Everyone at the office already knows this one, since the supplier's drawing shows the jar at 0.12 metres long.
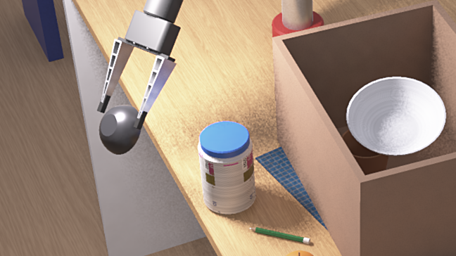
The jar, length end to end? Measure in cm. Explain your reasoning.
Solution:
Physical span: about 12.0 cm (your figure)
No estimate is needed, so the answer is 12.0 cm.
